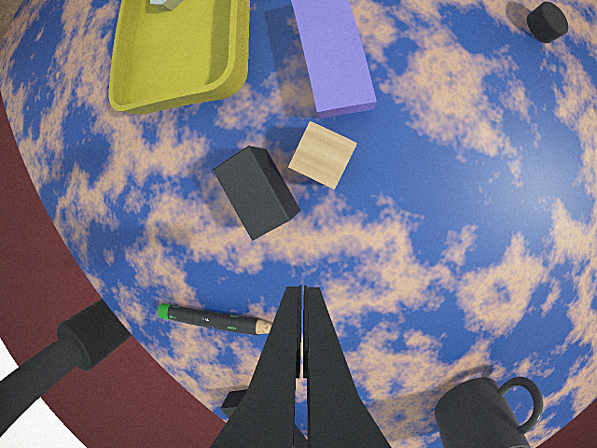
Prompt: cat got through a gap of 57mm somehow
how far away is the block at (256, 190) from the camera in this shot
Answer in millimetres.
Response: 179

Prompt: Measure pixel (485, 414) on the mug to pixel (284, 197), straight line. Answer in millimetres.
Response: 268

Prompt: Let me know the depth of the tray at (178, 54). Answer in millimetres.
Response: 208

